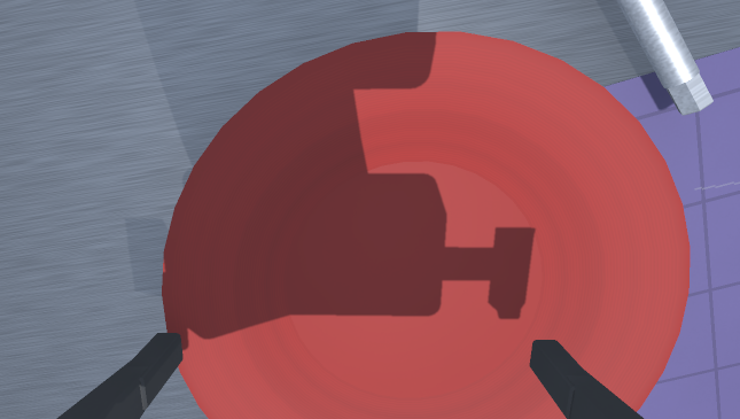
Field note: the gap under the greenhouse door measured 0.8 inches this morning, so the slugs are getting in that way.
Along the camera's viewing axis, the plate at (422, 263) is 5 inches out.
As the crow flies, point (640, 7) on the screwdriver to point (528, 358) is 4.4 inches.
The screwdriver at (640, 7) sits 4.1 inches from the camera.
